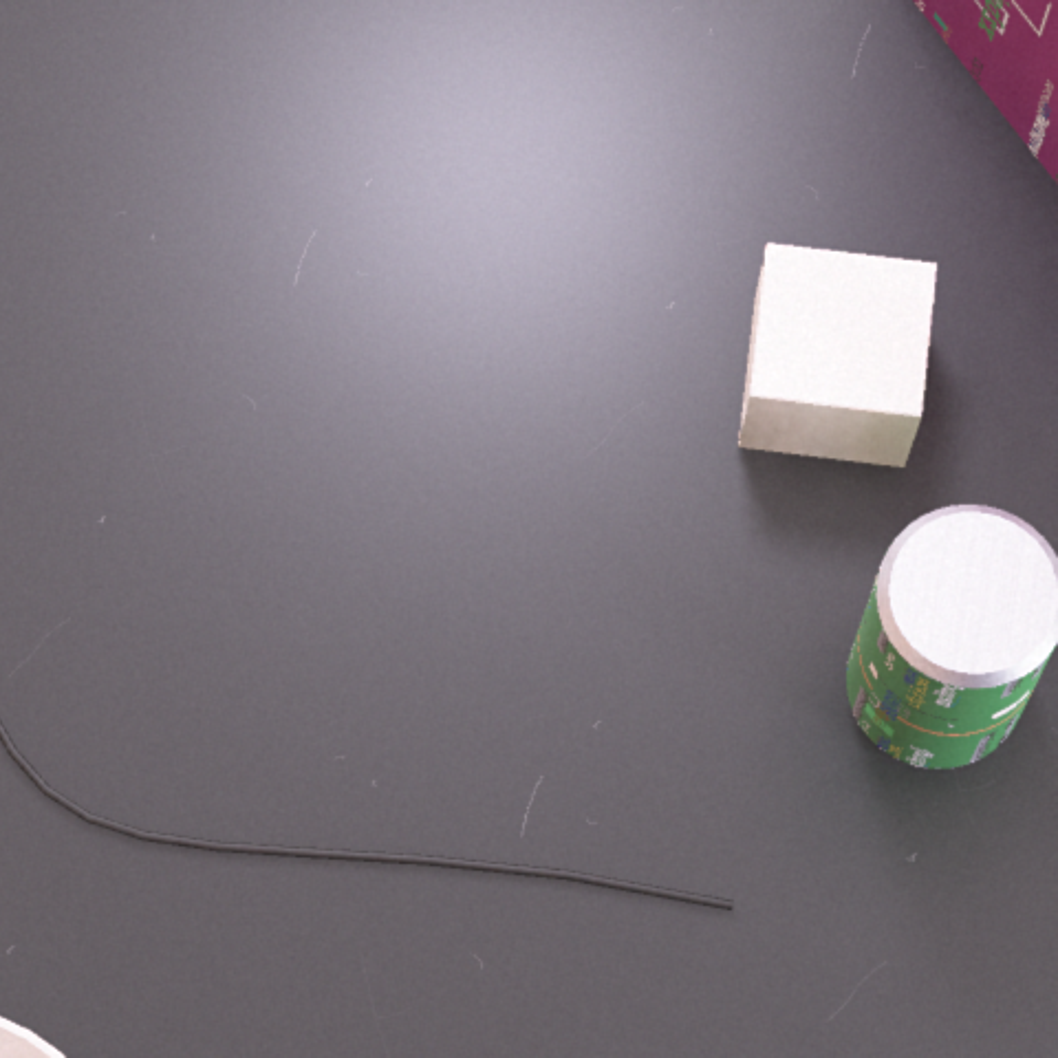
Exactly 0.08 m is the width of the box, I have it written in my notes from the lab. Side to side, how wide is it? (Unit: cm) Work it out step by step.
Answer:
Real size ≈ 8.0 cm, as given
Answer: 8.0 cm
